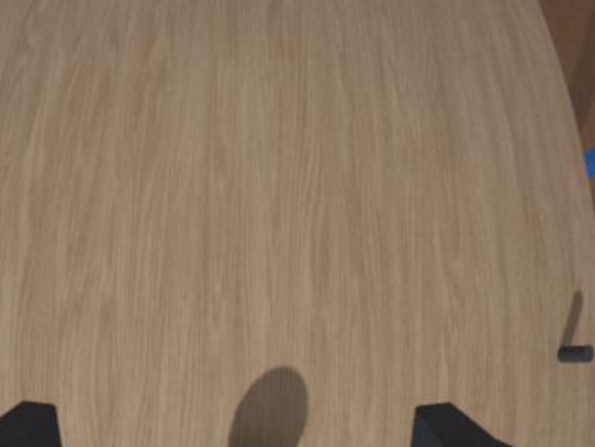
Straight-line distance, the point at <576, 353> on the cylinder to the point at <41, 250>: 0.589 metres.
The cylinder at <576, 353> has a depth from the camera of 0.453 metres.
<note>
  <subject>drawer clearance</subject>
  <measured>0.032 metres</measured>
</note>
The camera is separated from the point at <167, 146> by 0.442 metres.
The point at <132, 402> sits 0.375 metres from the camera.
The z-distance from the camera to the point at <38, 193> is 0.401 metres.
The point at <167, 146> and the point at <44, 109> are 0.144 metres apart.
